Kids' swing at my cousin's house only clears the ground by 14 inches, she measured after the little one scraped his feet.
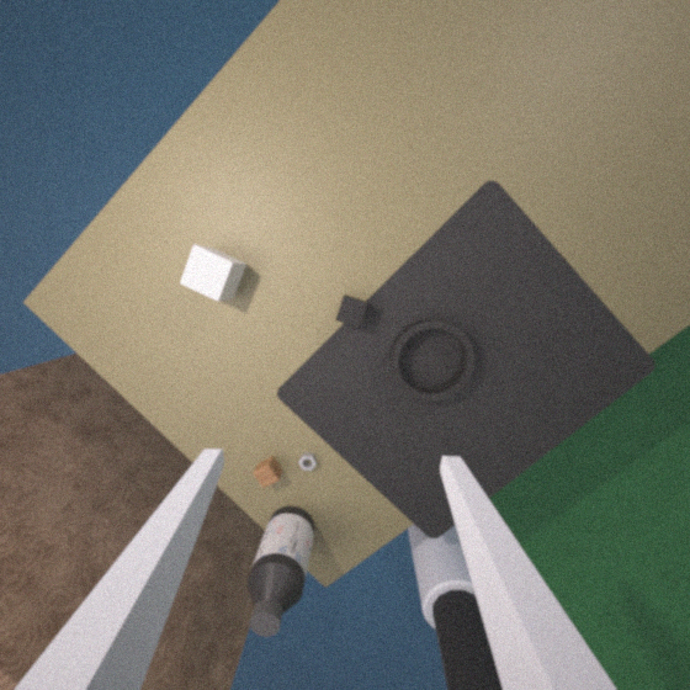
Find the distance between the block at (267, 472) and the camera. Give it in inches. 16.2 inches.
